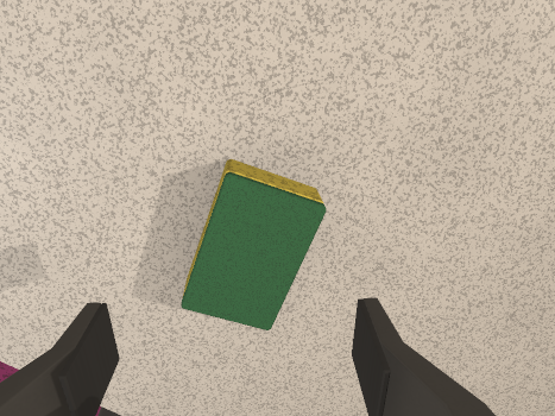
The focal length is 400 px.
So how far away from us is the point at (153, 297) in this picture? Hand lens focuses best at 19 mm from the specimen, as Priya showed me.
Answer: 282 mm
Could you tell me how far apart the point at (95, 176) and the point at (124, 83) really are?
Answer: 59 mm
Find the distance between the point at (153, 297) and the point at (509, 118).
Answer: 261 mm
